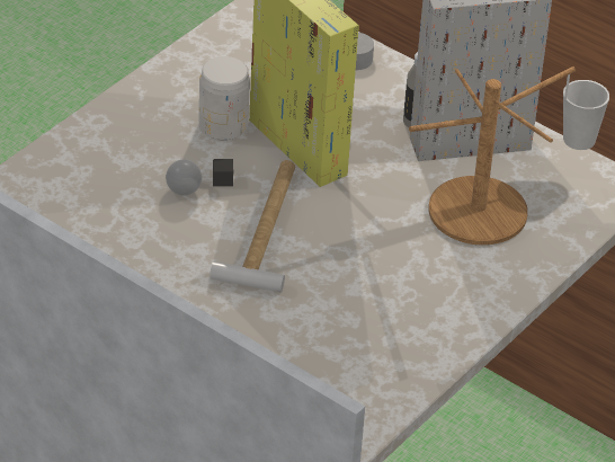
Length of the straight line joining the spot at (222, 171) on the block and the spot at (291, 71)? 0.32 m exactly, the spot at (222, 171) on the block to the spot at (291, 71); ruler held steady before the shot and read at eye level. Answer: 0.32 m, as you mentioned.
